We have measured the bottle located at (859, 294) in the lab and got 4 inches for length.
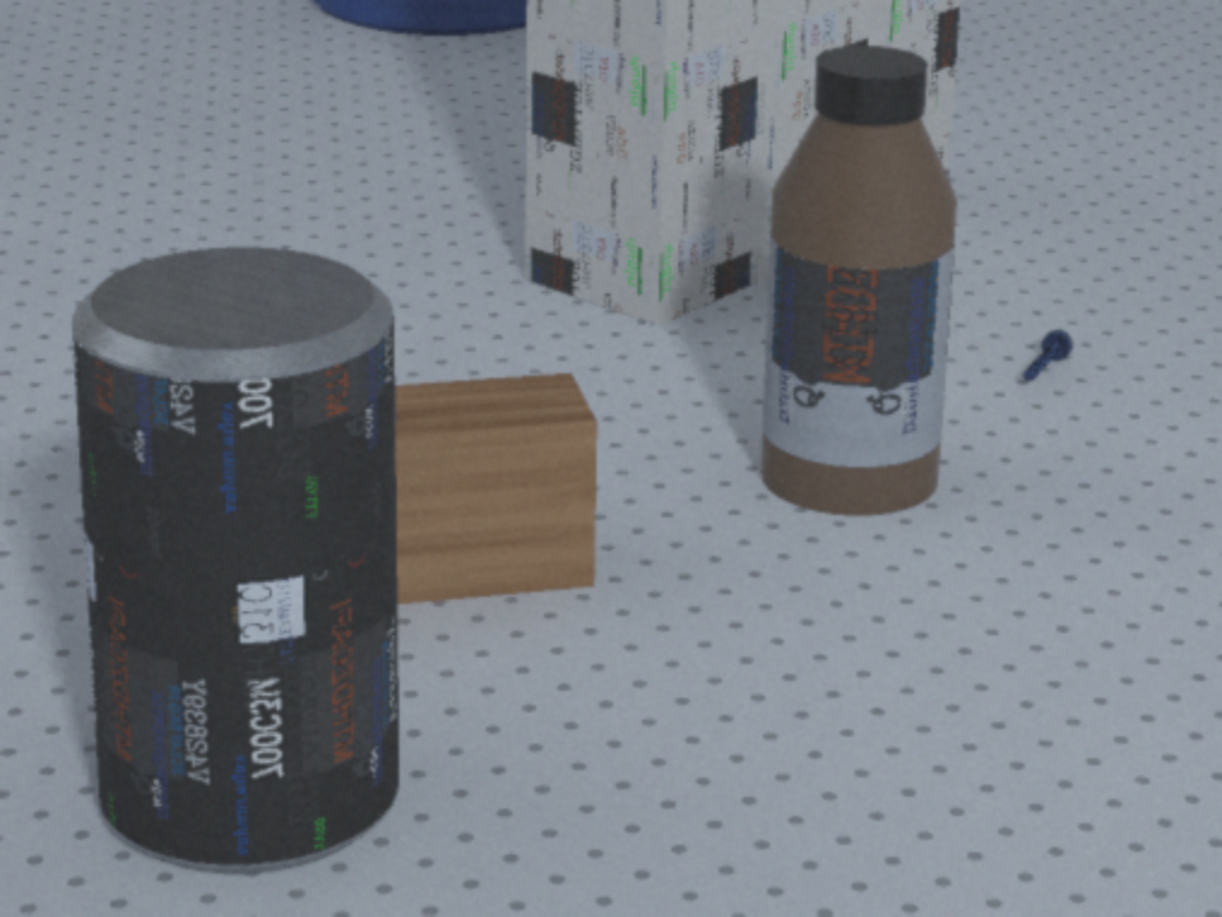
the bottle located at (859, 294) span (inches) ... 4
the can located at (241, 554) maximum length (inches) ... 4
